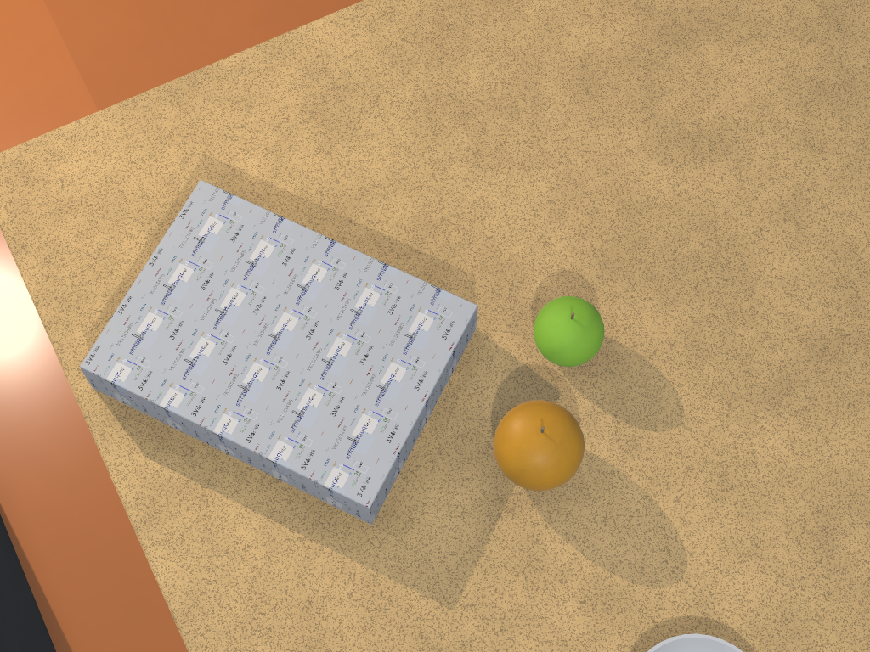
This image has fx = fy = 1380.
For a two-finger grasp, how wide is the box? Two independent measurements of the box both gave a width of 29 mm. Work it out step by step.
29 mm can't be right, so I'll go by the picture.
Distance from the camera ~ 123.6 cm
Endpoints: (140, 275), (428, 416)
Size in pixels = sqrt((428 - 140)**2 + (416 - 275)**2) = 321 px
True size = distance from the camera * size in pixels / focal length = 123.6 * 321 / 1380 = 28.8 cm
